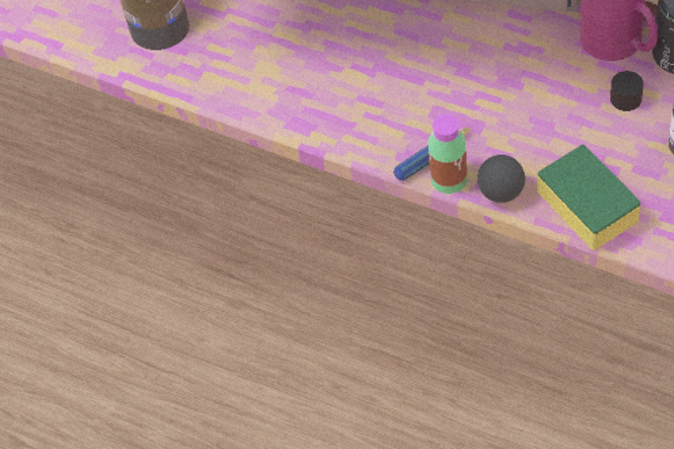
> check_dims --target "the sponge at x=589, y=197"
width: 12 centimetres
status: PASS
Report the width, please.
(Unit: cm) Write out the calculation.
Actual size ≈ 12.0 cm (given)
So the width is 12.0 cm.
